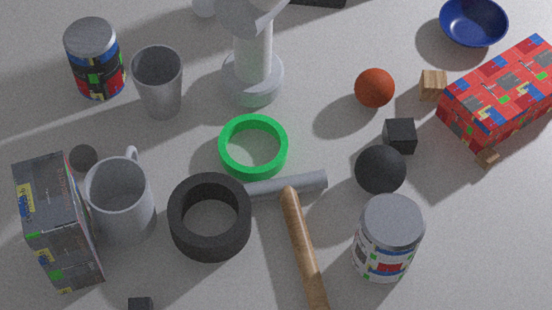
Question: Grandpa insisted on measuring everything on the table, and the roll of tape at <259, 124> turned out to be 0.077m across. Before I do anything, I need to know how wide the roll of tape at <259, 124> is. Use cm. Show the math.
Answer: Physical size ≈ 7.7 cm (as stated)
So the width is 7.7 cm.
